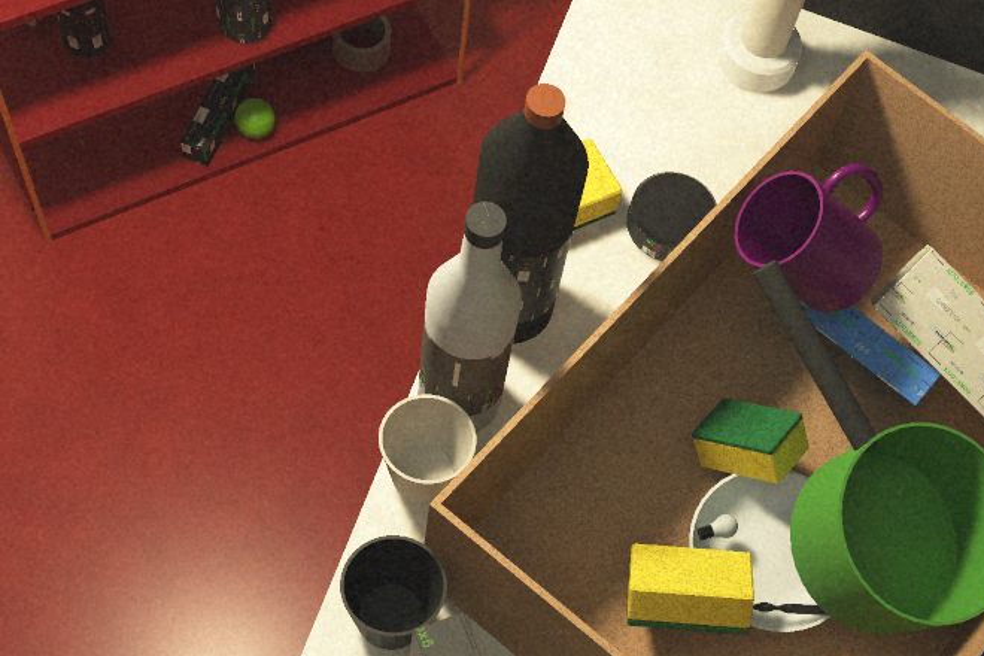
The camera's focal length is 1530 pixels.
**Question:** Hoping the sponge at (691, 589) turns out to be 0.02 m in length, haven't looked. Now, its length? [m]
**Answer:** Roughly 0.1 m.

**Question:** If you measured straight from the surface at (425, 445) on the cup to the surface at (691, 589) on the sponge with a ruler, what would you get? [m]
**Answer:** Roughly 0.29 m.

